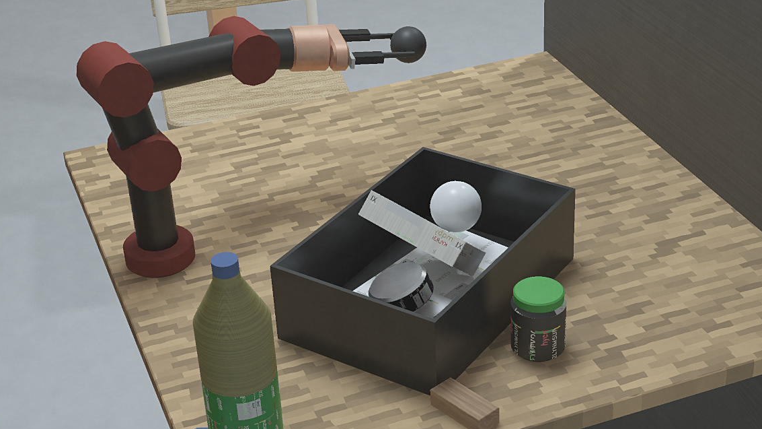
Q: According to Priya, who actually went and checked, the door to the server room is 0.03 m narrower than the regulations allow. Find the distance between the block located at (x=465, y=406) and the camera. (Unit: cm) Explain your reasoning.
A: Real span ≈ 9.4 cm
Edges: (435, 386), (494, 425)
Apparent span = √((494 - 435)² + (425 - 386)²) = 71 px
Focal length ≈ 1400 px
Distance from the camera = focal length × real span / apparent span = 1400 × 9.4 / 71 = 185.4 cm
